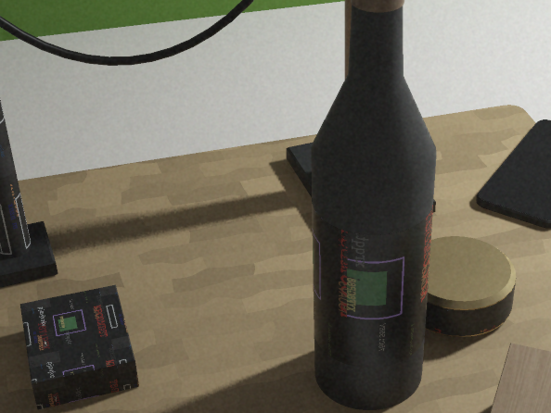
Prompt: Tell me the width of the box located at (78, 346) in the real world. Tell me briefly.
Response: Around 6.7 cm across.

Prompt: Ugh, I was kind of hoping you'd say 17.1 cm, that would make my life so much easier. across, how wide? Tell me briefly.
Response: Probably around 6.7 cm.

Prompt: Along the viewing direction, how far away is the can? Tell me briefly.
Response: About 78.4 cm from the camera.

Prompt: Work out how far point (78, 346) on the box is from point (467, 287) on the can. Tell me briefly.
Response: ~27.8 cm

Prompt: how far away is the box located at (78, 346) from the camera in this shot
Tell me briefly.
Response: Roughly 73.8 cm.

